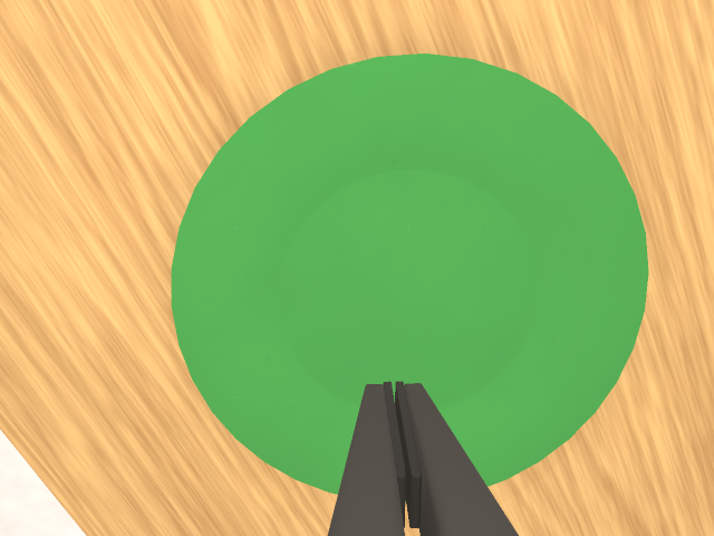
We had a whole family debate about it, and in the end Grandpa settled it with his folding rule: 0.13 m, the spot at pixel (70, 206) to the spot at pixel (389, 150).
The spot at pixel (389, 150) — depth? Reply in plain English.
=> That's 0.199 m.
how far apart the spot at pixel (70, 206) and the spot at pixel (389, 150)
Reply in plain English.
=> The stated value is 0.13 m.
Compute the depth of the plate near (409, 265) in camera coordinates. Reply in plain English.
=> Depth: 0.217 m.
